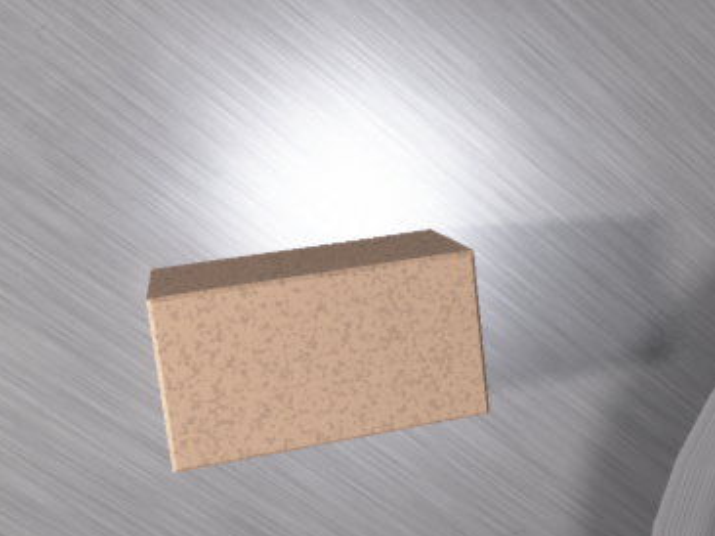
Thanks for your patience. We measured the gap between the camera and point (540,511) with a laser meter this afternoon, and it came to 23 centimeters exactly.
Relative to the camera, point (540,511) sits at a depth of 23 centimeters.
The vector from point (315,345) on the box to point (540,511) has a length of 8.6 centimeters.
